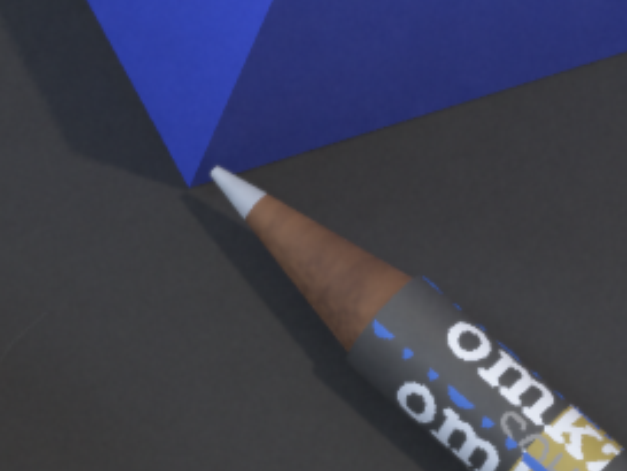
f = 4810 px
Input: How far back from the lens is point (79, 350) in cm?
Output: I'd estimate 73.4 centimeters.
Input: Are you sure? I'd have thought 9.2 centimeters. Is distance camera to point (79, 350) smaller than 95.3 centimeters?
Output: Yep.
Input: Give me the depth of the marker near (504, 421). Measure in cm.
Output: About 72.7 centimeters.
